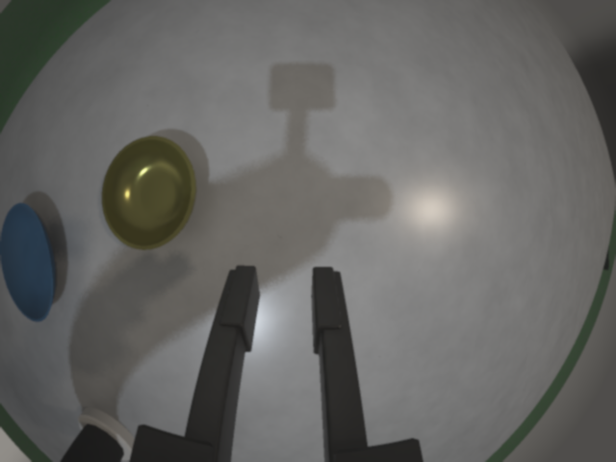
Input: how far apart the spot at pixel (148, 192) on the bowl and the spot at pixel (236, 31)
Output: 17.5 cm
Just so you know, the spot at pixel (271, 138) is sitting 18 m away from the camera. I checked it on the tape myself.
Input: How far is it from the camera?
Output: I think there's been a mix-up: it looks like 18.5 cm, not 18 m.
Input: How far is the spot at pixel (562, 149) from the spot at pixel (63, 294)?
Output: 79.5 cm
